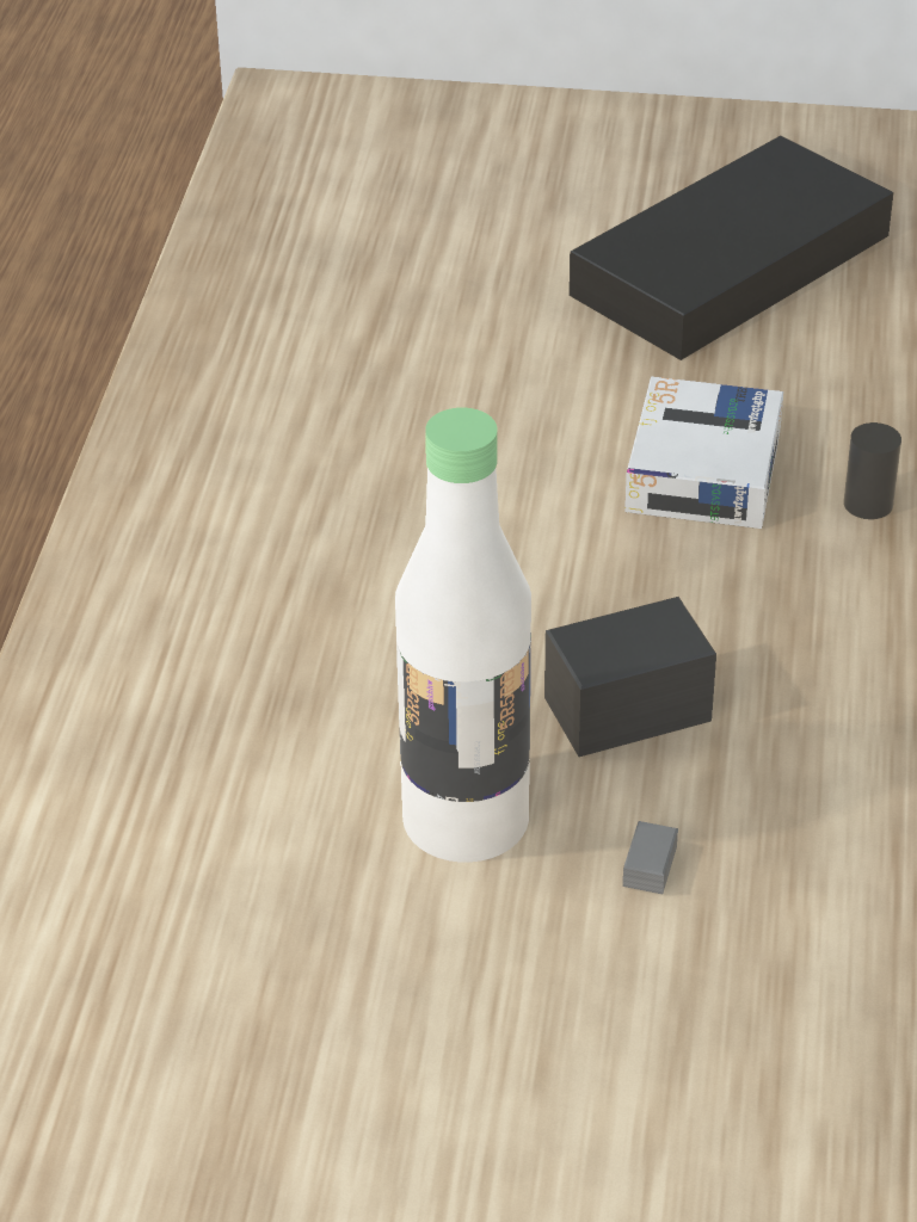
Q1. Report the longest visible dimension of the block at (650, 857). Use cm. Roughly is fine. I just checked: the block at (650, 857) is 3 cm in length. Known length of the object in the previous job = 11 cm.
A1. 3 cm.

